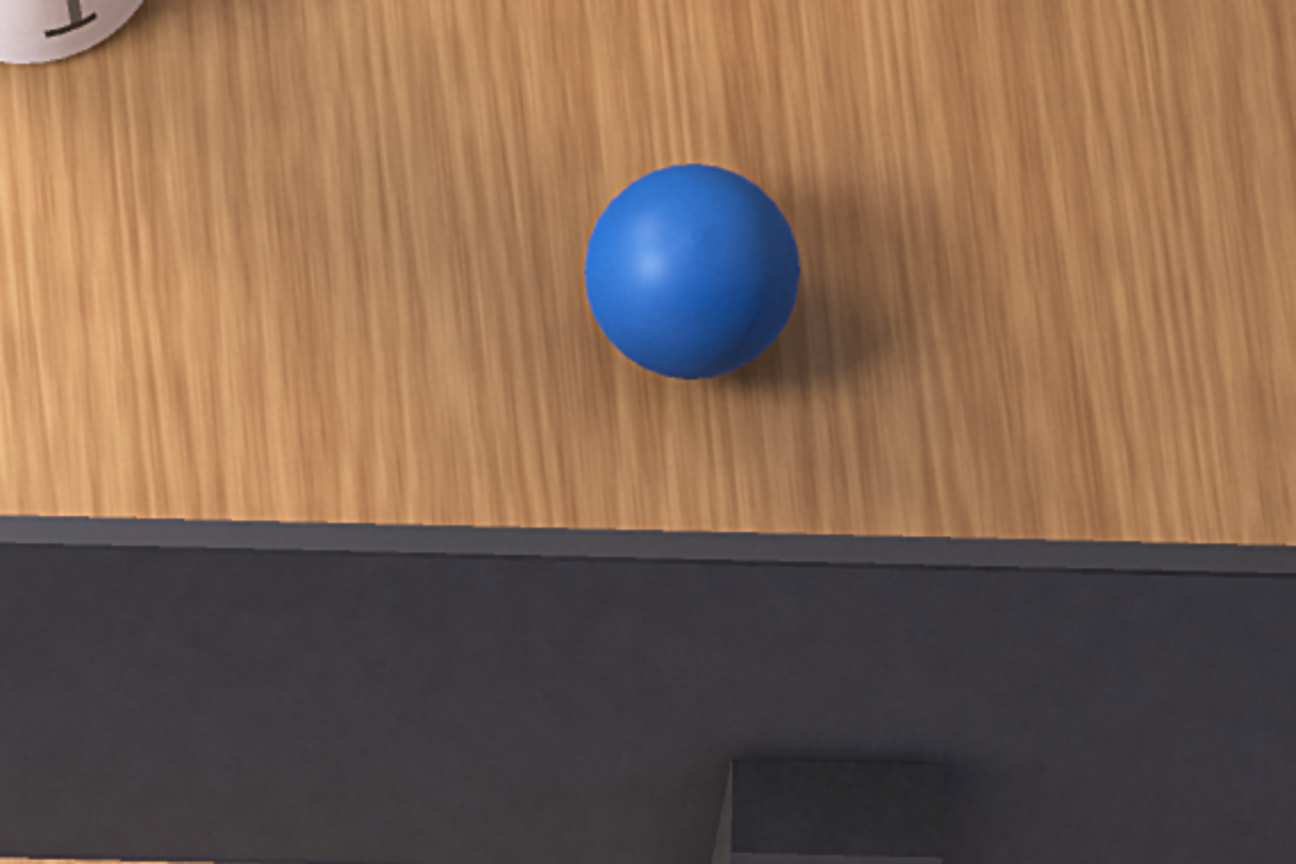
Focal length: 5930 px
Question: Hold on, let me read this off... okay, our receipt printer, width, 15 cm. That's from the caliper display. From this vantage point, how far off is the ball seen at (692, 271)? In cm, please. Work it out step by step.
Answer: Actual size: about 6.6 cm
Edge pixels: (617, 346), (768, 195)
Size in the image = sqrt((768 - 617)^2 + (346 - 195)^2) = 214 px
Distance from the camera = focal length * actual size / size in the image = 5930 * 6.6 / 214 = 182.9 cm
